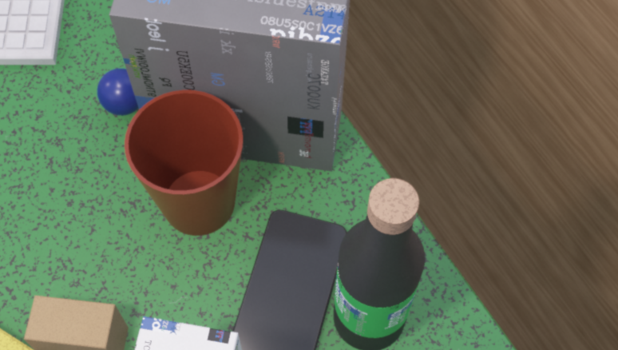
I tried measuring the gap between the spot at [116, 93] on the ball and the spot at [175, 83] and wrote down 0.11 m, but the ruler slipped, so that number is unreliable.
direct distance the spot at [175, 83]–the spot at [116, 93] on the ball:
0.108 m.
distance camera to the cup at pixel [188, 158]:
0.802 m.
